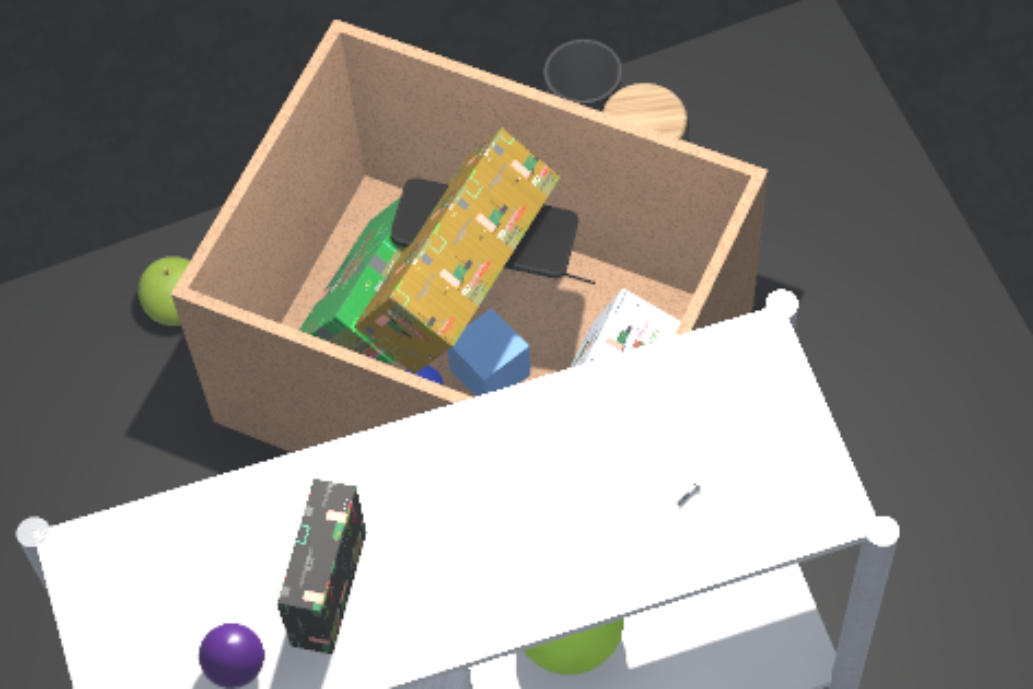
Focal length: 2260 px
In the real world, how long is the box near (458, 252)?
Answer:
0.21 m.
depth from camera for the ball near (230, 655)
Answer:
1.35 m.
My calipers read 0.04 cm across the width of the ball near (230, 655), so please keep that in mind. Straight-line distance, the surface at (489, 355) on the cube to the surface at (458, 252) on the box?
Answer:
0.16 m.
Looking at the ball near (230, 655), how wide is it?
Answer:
That 0.04 cm doesn't fit this picture. I'd estimate 0.04 m.
